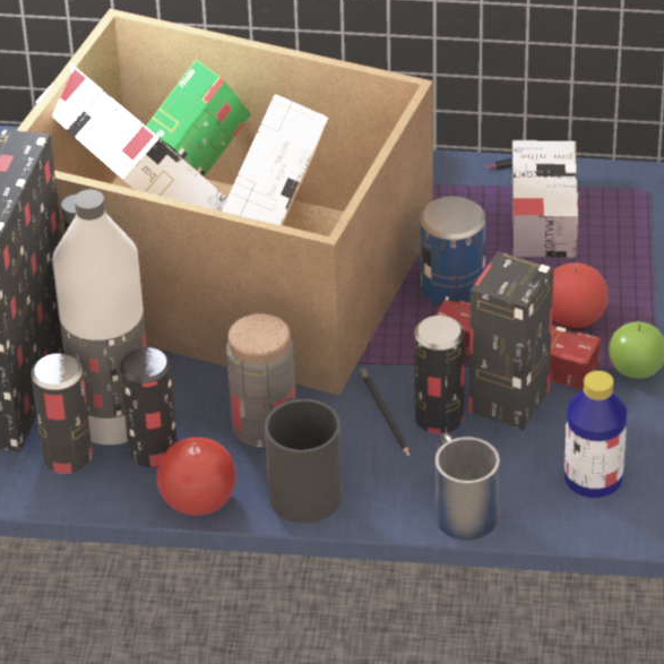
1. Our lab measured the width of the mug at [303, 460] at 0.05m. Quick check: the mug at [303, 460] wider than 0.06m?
No
